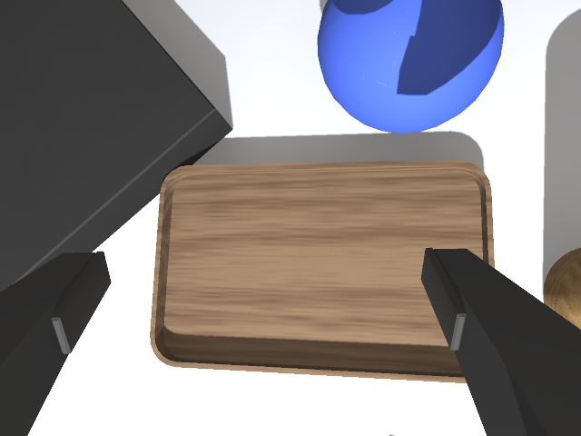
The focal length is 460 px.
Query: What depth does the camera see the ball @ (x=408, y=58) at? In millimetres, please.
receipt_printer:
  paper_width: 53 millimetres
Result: Approximately 145 millimetres
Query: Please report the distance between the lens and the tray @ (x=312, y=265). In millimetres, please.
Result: Approximately 196 millimetres
